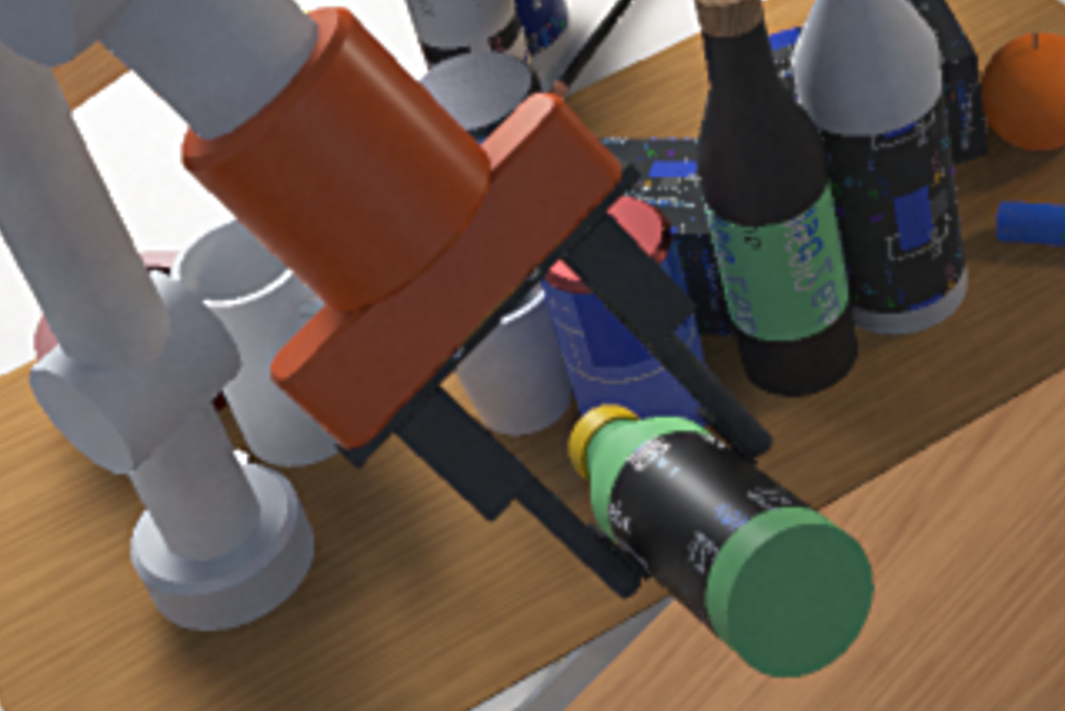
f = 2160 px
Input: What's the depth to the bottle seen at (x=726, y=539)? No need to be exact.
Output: approx. 0.67 m
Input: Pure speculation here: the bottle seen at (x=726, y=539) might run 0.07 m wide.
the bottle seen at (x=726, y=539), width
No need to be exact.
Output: approx. 0.05 m
